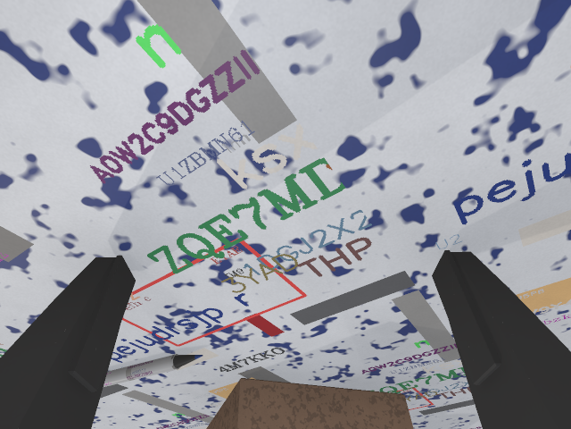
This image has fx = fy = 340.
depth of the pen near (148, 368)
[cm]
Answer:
17.3
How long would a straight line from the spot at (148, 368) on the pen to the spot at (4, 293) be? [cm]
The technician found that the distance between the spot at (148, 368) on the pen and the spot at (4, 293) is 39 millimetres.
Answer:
3.9
